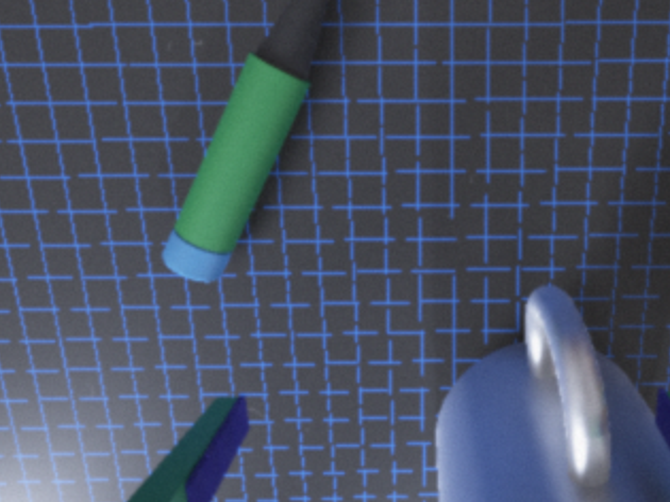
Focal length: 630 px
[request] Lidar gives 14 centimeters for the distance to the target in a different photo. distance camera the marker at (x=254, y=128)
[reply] 19 centimeters.
